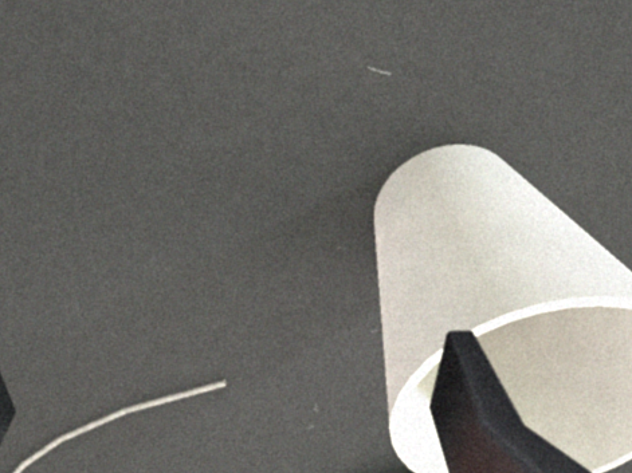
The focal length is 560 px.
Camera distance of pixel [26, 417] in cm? 31.9 cm
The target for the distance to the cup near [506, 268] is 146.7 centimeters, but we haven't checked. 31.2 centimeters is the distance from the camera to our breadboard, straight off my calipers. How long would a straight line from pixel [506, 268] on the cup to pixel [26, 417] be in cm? 29.1 cm
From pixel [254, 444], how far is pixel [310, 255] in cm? 15.4 cm
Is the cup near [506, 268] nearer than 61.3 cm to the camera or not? yes
